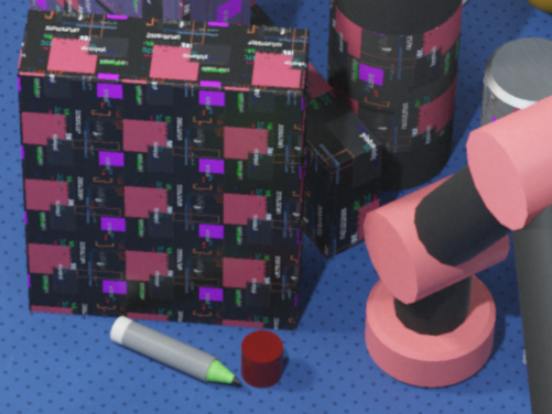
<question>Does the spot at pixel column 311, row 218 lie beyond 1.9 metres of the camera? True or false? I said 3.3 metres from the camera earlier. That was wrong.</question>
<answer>True</answer>
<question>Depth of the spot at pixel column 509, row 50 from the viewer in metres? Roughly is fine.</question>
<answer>2.6</answer>
